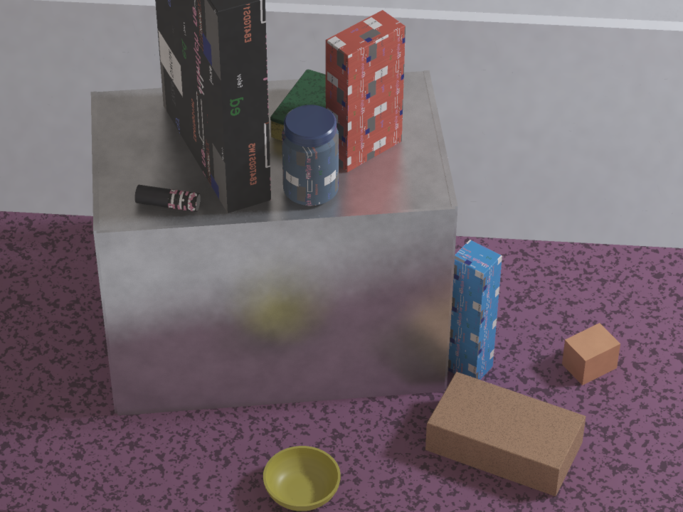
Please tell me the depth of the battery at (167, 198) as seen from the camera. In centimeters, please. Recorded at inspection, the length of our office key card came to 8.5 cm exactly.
218
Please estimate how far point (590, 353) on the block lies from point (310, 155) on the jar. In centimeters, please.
48
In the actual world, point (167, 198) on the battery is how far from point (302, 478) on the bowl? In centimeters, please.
38
